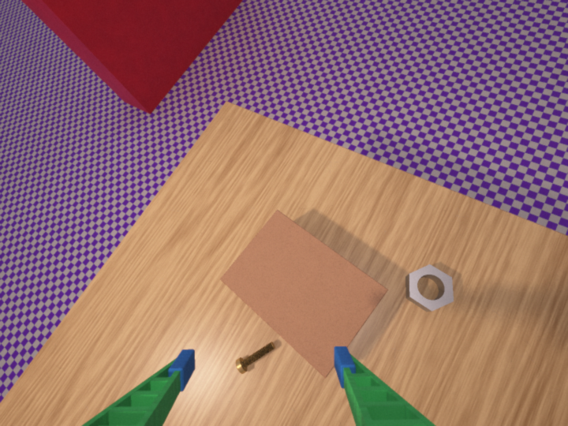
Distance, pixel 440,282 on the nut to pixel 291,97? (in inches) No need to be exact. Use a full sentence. The straight-line distance between pixel 440,282 on the nut and pixel 291,97 is 45 in.
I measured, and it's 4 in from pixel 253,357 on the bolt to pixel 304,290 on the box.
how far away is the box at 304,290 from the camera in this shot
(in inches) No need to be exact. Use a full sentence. In camera coordinates, the box at 304,290 has a depth of 11 in.
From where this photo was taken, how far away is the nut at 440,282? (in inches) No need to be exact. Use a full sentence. Relative to the camera, the nut at 440,282 sits at a depth of 12 in.
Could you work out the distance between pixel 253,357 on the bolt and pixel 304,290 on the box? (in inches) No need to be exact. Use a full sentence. A straight line from pixel 253,357 on the bolt to pixel 304,290 on the box would be 4 in long.
